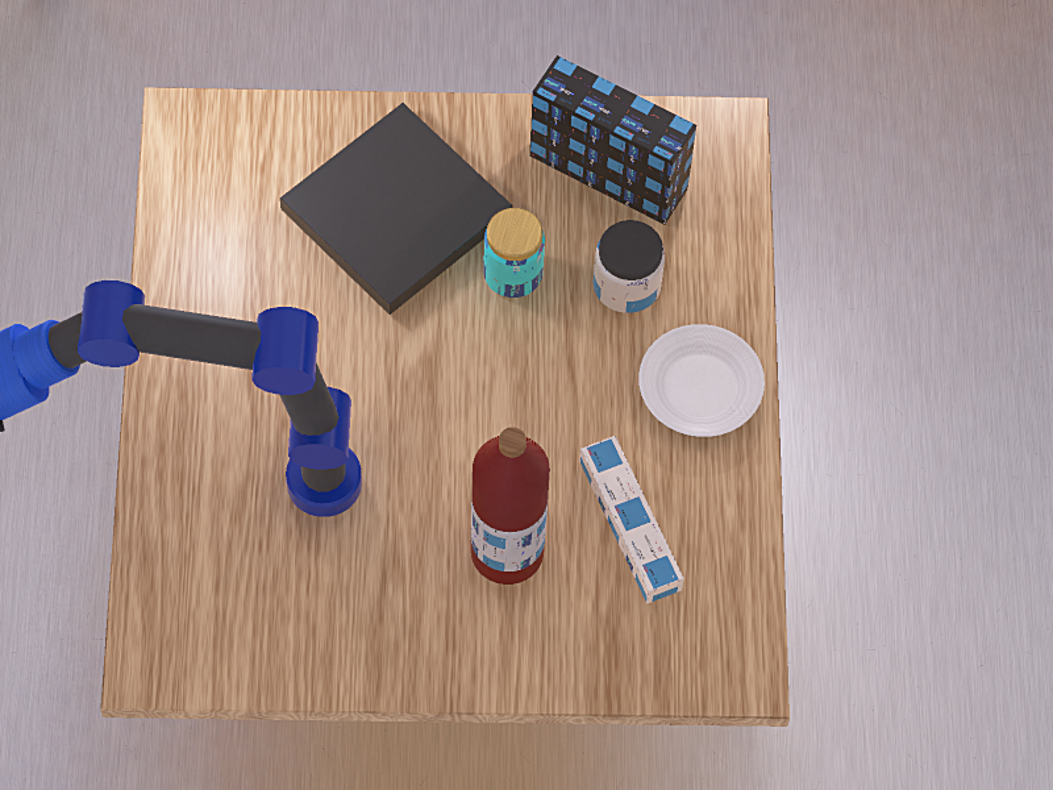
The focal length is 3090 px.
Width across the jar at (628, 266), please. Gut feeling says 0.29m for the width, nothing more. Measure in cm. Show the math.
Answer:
Distance ≈ 377.9 cm
Edge pixels: (596, 263), (662, 269)
Size in the image = √((662 - 596)² + (269 - 263)²) = 66 px
True size = distance × size in the image / focal length = 377.9 × 66 / 3090 = 8.1 cm
